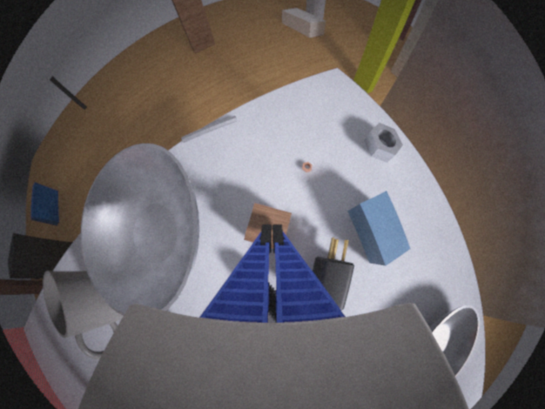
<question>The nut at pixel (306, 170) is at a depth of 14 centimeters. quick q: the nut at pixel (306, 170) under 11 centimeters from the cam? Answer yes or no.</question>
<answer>no</answer>
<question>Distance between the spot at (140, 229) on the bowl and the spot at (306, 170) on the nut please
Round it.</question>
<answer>15 centimeters</answer>
